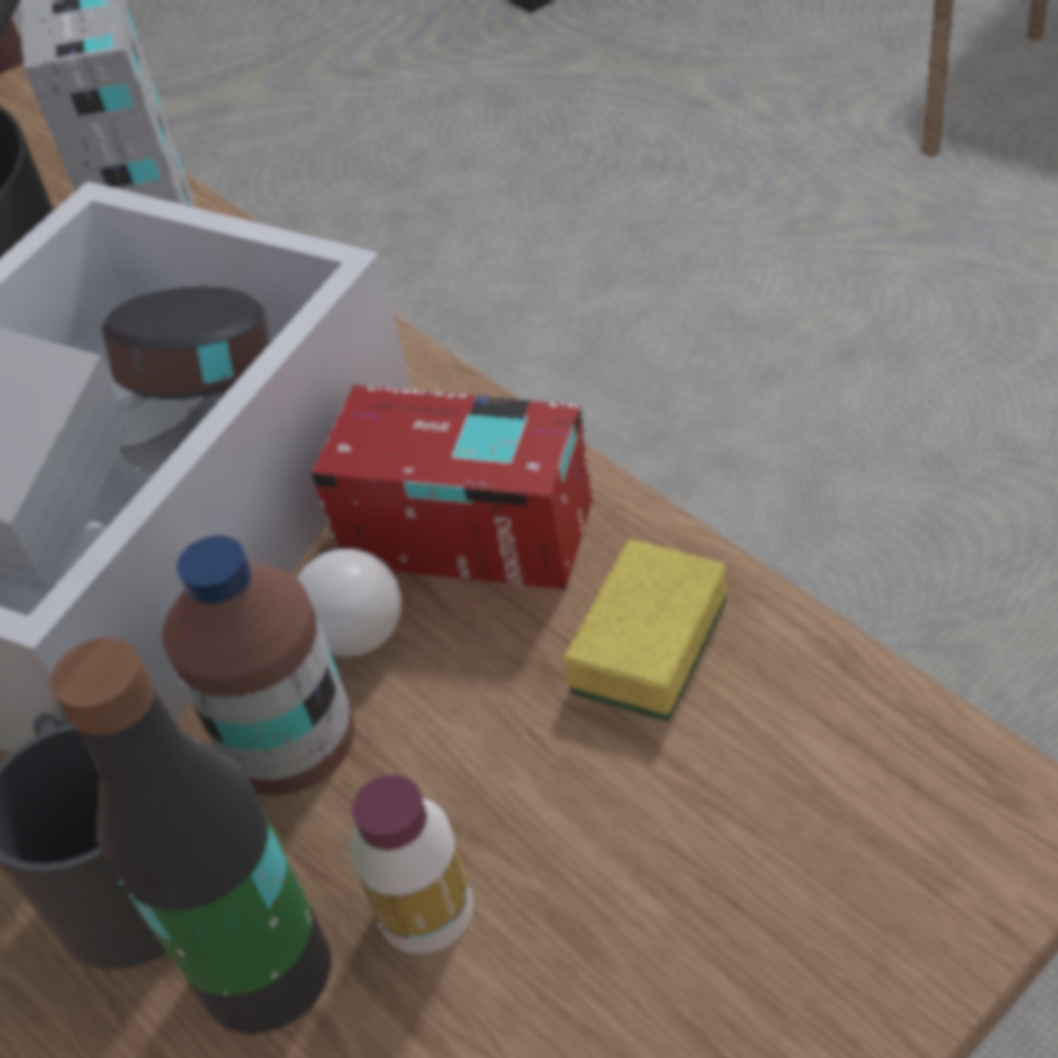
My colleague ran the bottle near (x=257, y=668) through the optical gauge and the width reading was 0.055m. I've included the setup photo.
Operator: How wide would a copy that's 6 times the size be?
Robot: 0.33m
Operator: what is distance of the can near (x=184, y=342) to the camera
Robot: 0.67m
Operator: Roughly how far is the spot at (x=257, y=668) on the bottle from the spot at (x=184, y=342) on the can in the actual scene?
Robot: 0.174m
